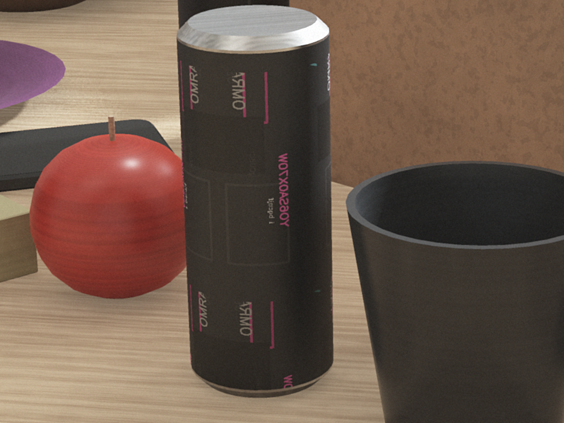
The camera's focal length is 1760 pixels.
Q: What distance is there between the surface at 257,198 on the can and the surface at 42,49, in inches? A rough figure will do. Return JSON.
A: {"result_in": 19}
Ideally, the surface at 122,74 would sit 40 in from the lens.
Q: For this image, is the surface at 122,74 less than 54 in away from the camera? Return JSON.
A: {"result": true}
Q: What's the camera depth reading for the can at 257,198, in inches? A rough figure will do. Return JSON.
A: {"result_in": 24}
